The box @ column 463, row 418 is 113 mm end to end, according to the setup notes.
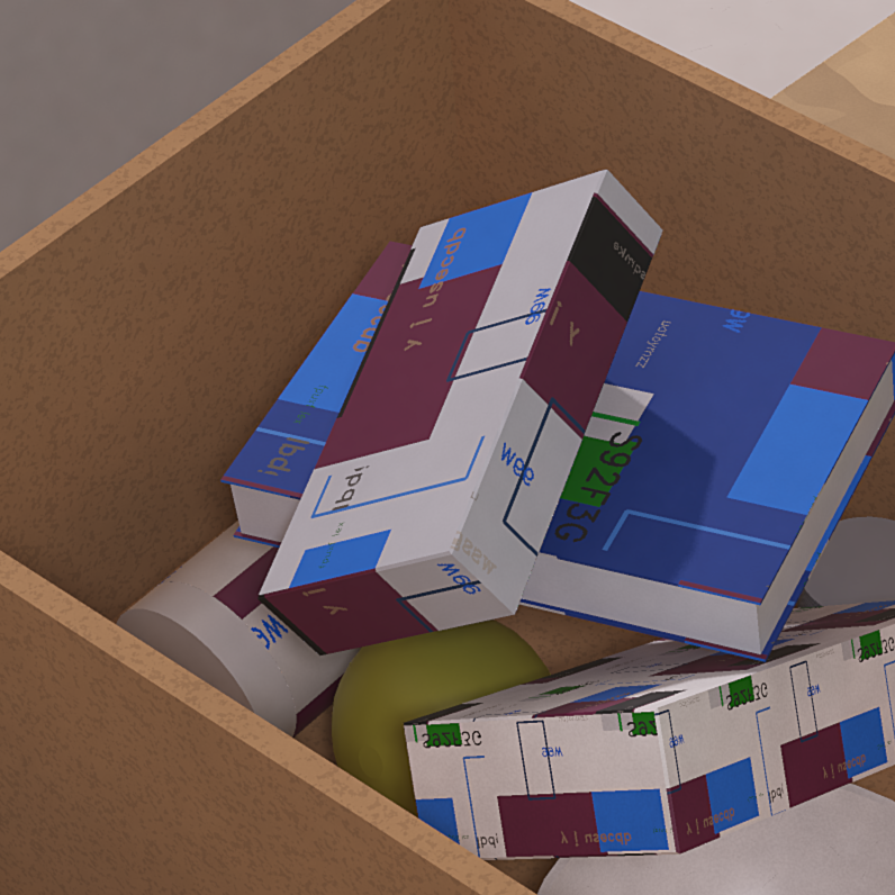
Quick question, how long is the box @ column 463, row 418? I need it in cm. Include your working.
Physical size = 11.3 cm (your figure)
So the length is 11.3 cm.
